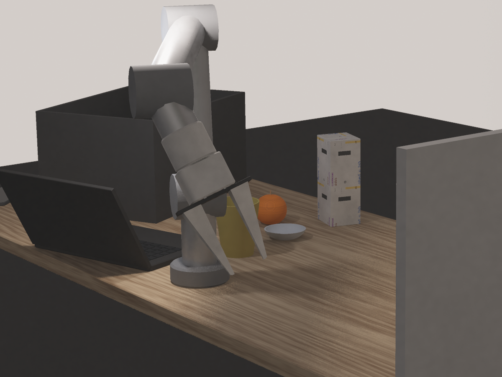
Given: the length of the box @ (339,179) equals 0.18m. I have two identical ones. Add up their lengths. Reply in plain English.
That comes to 0.36m.

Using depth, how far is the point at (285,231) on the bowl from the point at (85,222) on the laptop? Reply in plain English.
Measured in 3D, the distance from the point at (285,231) on the bowl to the point at (85,222) on the laptop is 0.42m.

